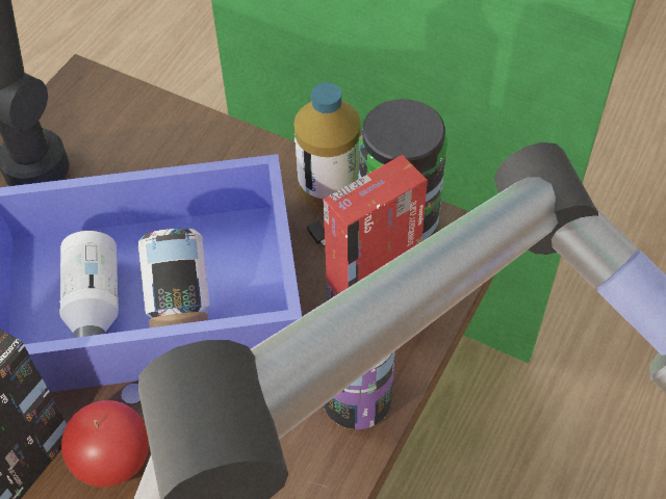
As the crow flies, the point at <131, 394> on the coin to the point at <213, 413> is 56.9 centimetres.
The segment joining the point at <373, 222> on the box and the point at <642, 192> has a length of 132.4 centimetres.
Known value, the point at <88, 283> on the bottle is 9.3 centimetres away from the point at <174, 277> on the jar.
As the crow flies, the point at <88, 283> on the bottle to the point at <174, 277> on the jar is 9.3 centimetres.
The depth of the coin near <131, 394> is 97.8 centimetres.
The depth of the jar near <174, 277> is 95.5 centimetres.
